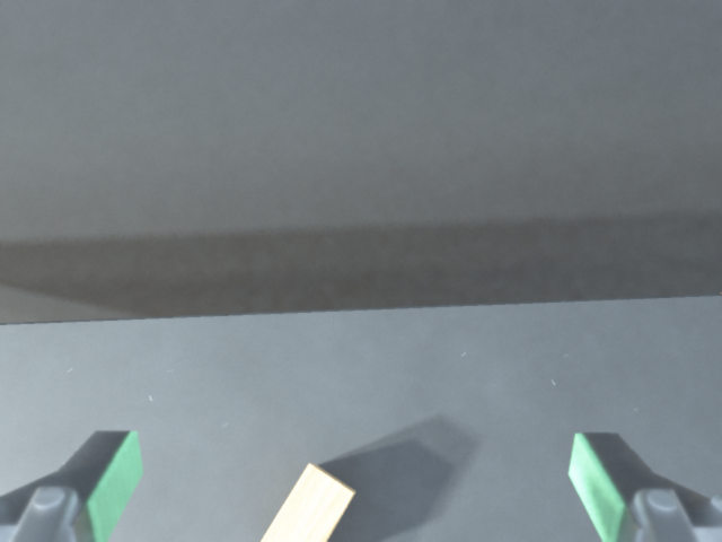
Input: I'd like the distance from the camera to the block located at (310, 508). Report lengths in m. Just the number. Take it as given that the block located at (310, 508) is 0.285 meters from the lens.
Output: 0.285
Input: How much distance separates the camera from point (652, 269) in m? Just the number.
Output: 0.719
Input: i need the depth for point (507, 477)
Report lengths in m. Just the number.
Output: 0.324
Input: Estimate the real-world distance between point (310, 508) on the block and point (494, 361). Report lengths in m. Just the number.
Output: 0.138
